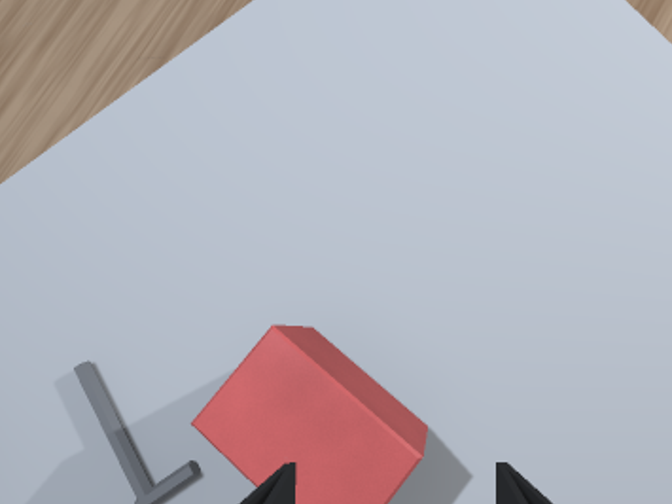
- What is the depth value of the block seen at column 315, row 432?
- Approximately 18.8 cm
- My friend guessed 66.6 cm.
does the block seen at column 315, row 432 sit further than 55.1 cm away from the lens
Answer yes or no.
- No
